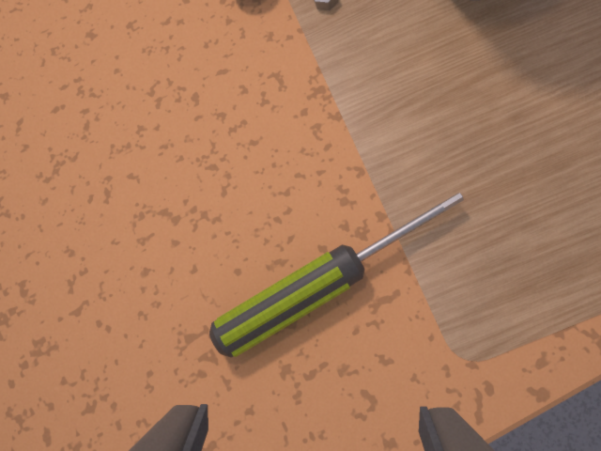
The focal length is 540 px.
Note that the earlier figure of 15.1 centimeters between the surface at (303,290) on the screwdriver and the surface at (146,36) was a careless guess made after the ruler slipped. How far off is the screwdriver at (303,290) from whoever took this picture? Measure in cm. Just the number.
23.1
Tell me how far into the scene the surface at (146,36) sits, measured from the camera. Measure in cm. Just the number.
32.1
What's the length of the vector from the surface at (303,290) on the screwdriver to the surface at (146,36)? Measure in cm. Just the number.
19.1
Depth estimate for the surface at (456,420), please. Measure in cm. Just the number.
10.9
